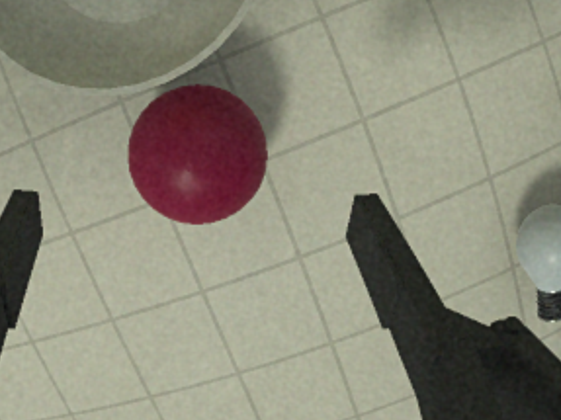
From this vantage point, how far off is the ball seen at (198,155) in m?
0.195 m
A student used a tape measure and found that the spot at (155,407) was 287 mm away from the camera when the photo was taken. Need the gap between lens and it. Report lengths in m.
0.287 m
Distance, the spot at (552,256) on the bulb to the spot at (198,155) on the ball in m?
0.164 m
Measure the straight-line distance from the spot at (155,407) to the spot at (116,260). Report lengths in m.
0.087 m
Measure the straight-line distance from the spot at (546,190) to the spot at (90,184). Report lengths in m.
0.225 m
